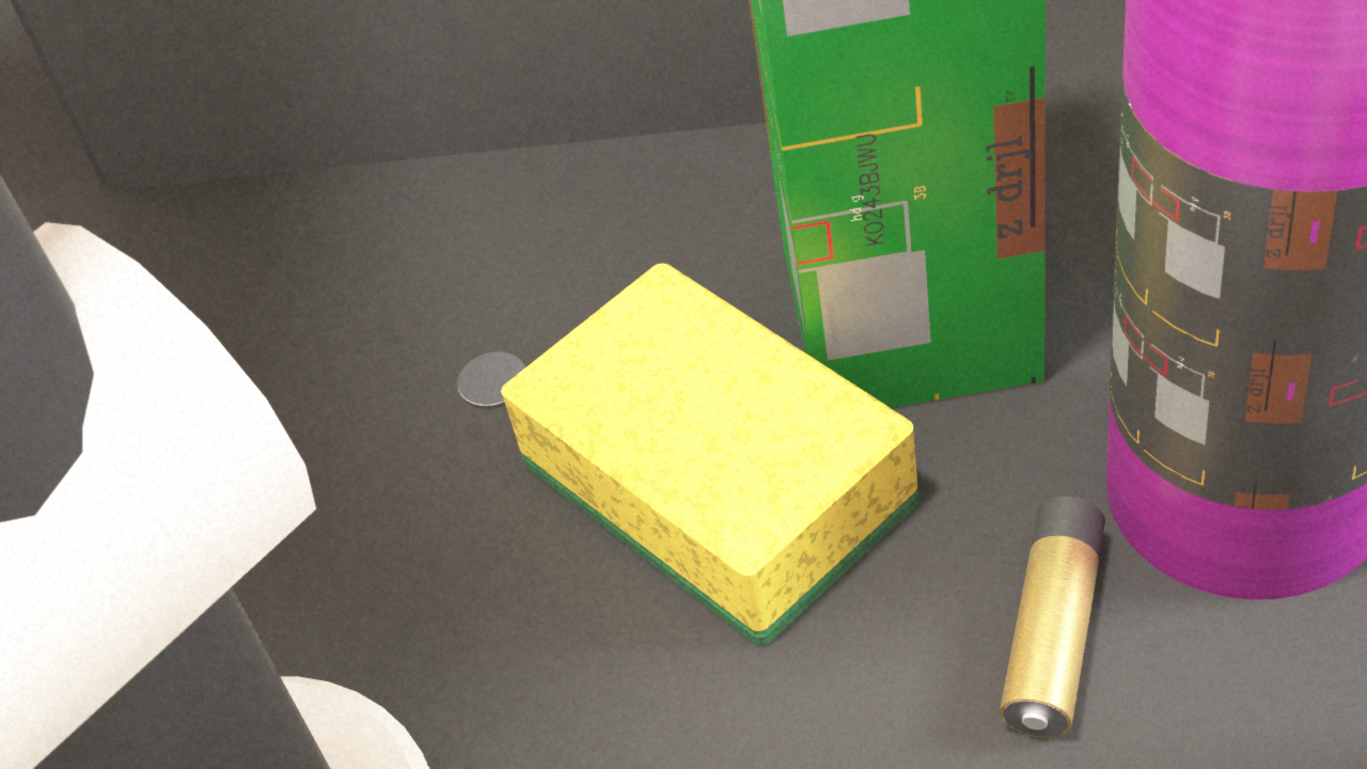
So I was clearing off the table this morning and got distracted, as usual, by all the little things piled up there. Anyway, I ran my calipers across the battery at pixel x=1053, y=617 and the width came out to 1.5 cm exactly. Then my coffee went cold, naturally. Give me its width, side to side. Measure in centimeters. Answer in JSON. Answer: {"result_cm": 1.5}
